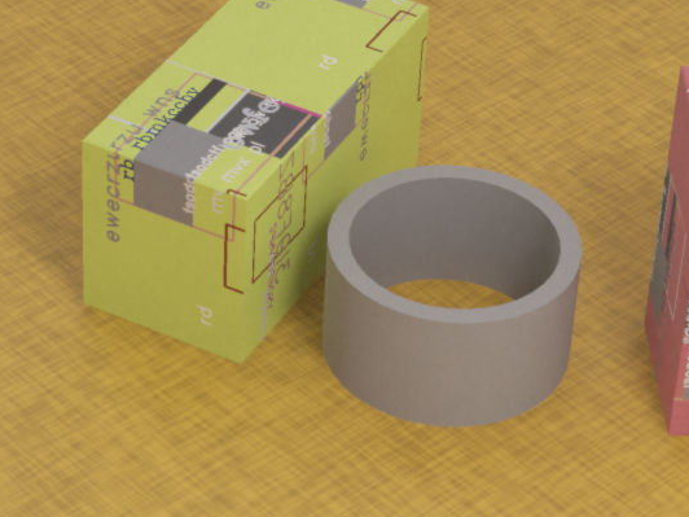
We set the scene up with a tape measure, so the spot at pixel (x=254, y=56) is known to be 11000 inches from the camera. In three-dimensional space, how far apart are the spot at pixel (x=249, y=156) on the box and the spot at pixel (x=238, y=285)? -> 1.8 inches
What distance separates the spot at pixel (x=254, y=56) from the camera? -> 11000 inches can't be right. It looks like about 43.2 inches.
